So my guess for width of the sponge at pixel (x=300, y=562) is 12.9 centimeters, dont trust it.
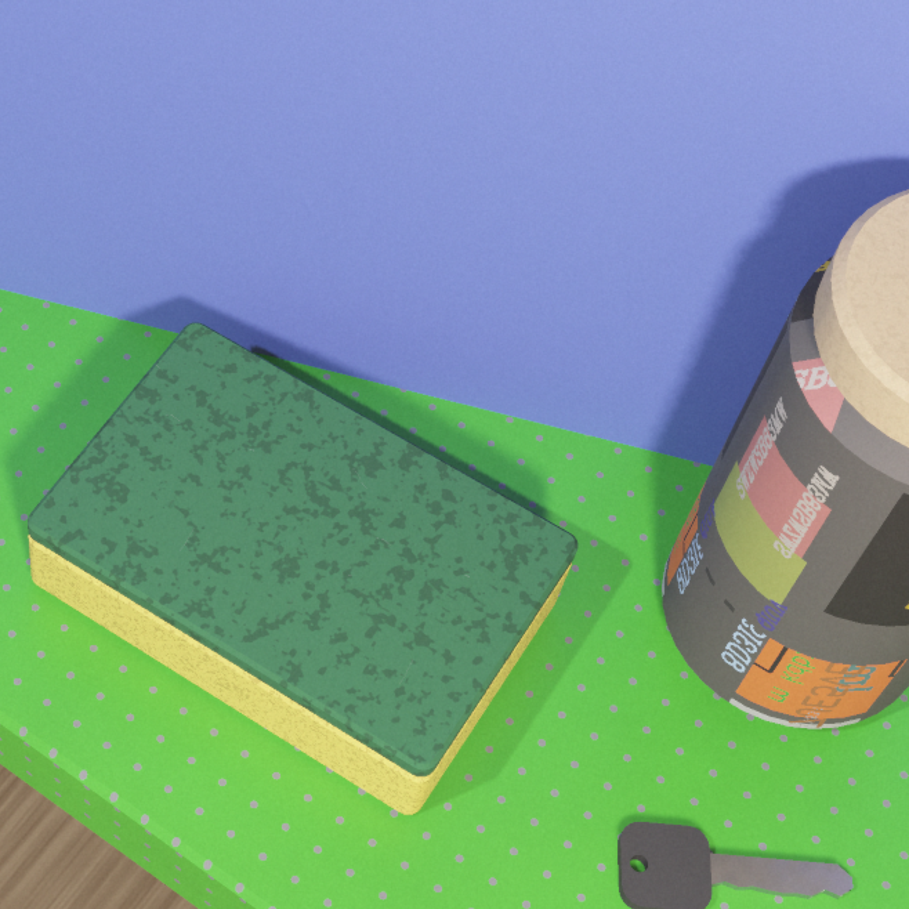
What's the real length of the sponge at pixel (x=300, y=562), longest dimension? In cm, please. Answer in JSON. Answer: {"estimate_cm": 10.8}
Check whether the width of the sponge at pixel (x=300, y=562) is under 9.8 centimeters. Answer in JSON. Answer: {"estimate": true}
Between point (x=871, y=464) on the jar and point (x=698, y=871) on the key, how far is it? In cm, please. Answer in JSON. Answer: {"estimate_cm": 11.4}
